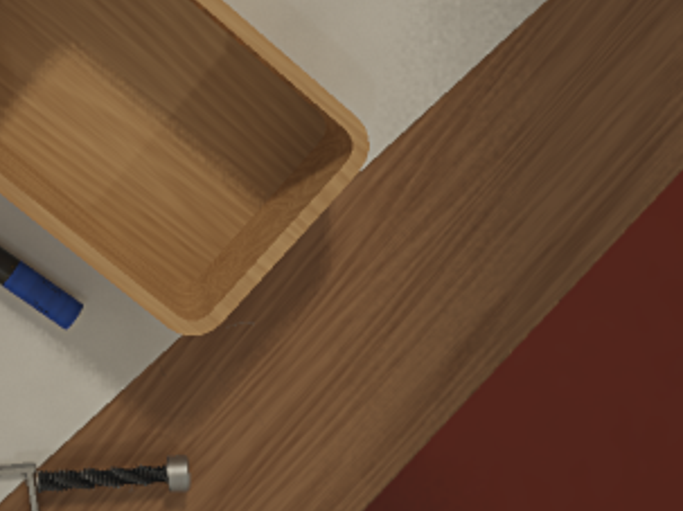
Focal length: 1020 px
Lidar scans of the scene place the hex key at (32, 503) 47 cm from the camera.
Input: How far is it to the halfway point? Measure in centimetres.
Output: 23.5
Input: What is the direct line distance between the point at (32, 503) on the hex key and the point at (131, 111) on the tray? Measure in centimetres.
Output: 19.4
